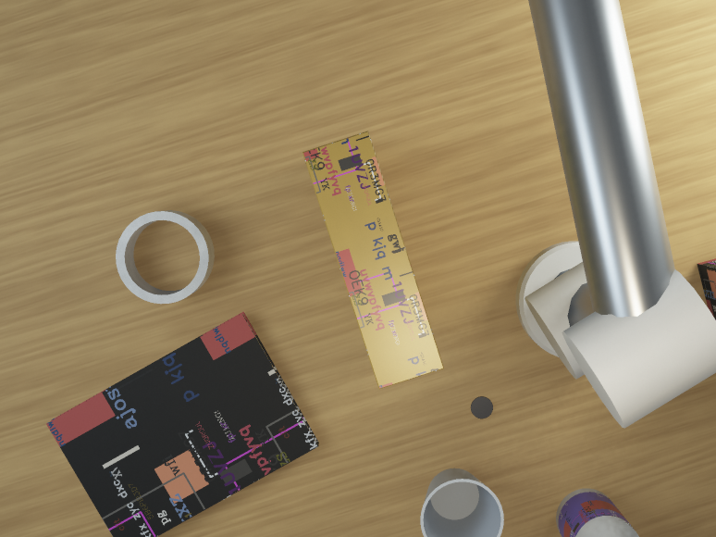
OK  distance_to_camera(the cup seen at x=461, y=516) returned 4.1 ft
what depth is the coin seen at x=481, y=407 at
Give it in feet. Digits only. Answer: 4.1
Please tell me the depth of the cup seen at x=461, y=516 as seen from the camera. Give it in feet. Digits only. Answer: 4.1
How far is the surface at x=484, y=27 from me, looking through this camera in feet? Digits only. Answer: 4
